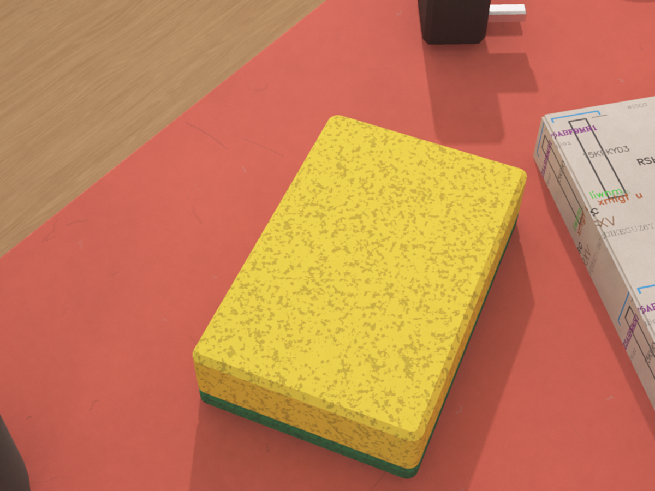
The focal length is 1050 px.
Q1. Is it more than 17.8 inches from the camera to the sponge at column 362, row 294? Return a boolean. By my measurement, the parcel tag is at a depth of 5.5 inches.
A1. False

